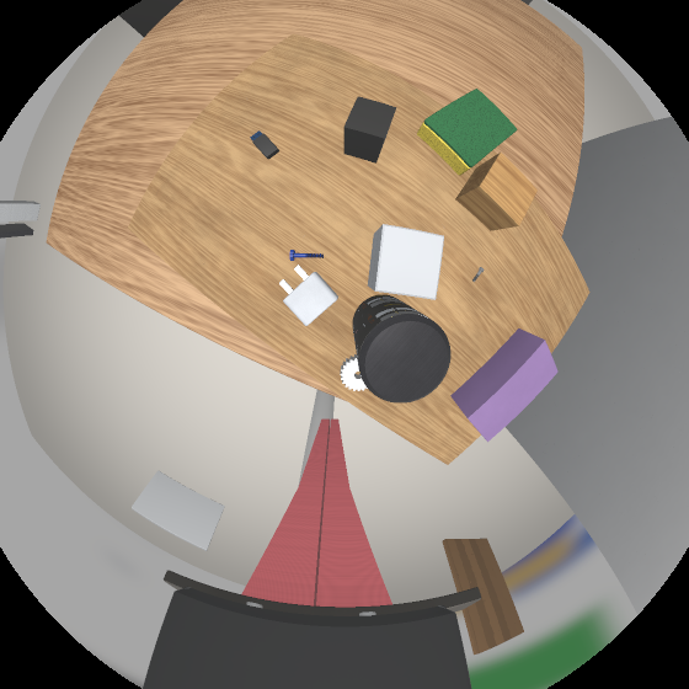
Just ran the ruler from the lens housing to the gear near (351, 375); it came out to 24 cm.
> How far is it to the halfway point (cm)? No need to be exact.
12
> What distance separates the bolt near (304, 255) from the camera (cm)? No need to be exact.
21
